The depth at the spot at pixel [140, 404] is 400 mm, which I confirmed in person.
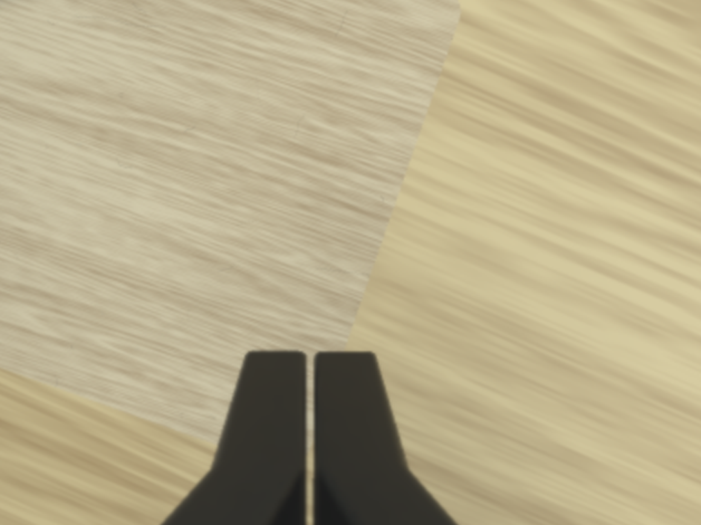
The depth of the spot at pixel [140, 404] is 400 mm.
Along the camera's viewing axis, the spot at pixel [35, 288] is 391 mm out.
